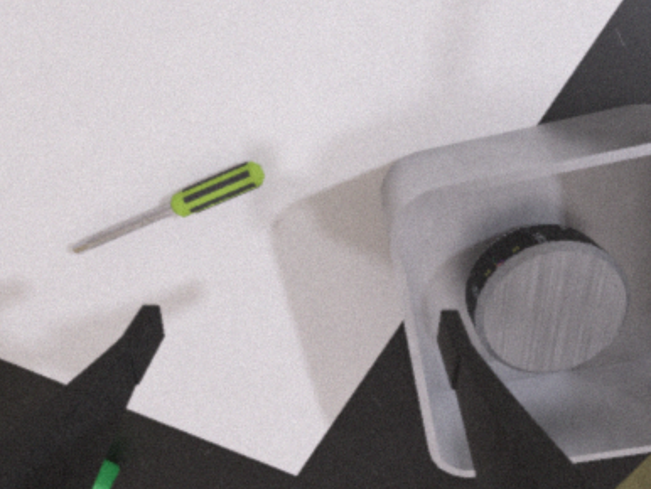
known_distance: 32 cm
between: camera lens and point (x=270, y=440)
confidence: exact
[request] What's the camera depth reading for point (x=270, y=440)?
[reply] 32 cm
